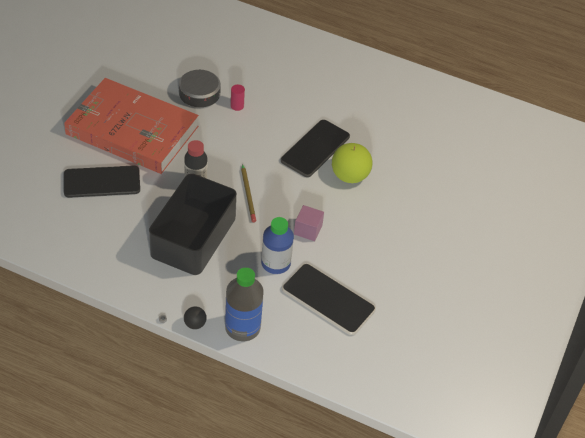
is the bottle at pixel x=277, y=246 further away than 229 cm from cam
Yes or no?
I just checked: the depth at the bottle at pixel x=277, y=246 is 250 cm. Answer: yes
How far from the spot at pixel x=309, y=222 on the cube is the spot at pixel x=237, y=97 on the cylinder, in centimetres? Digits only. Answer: 45
